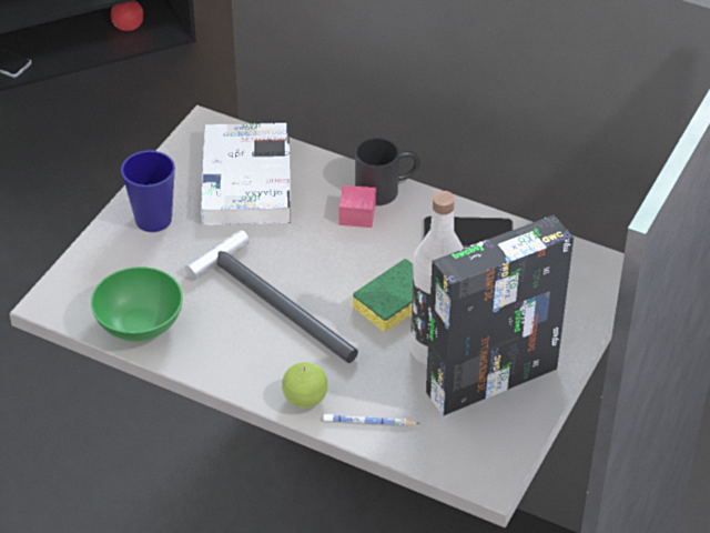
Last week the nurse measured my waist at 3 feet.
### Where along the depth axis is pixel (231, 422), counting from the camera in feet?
about 12 feet

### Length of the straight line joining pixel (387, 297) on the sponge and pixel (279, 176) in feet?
about 1 foot

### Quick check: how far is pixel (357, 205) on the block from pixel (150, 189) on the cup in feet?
about 1 foot

